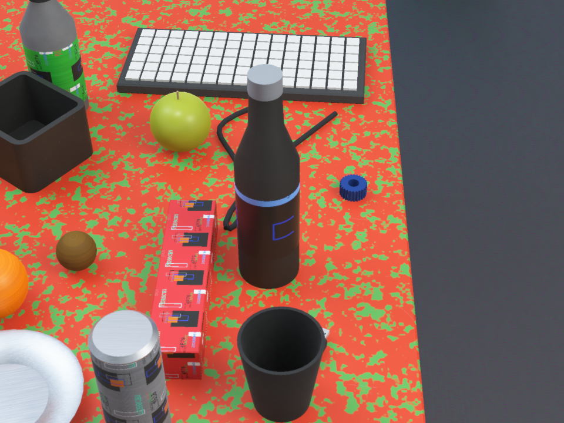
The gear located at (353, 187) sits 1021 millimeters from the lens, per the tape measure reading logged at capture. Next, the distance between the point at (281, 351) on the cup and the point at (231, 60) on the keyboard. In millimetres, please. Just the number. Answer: 479
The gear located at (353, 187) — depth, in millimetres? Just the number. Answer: 1021
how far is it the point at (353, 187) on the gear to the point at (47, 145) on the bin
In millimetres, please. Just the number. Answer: 329
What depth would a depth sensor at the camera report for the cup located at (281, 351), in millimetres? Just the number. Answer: 836
